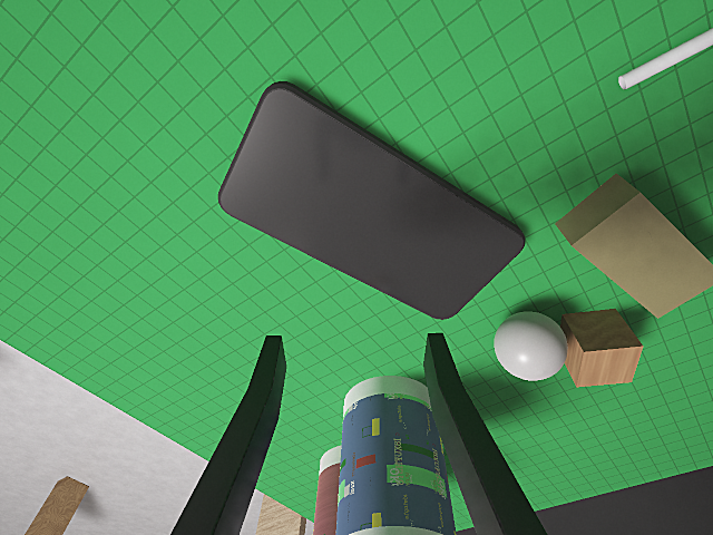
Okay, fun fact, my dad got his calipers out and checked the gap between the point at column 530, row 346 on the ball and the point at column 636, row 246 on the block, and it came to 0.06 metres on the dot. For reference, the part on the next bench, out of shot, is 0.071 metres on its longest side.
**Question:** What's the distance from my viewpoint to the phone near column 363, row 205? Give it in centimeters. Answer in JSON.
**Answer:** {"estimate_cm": 16.9}

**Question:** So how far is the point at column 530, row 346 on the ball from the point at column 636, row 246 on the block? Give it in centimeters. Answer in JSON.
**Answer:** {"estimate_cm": 6}

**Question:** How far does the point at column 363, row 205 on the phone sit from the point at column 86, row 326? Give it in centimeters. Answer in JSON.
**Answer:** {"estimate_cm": 17.5}

